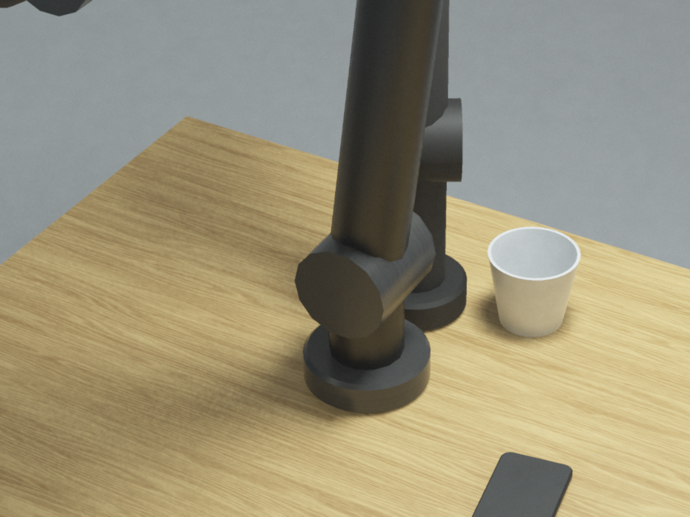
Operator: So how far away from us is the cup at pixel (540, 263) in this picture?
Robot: 1.98 m.
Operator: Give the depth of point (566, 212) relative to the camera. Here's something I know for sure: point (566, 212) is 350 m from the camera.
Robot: About 3.43 m, going by the photo. Is 350 m a typo?
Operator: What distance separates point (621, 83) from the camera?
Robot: 3.8 m.
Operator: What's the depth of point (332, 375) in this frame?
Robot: 1.85 m.
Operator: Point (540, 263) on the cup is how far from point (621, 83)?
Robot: 1.88 m.
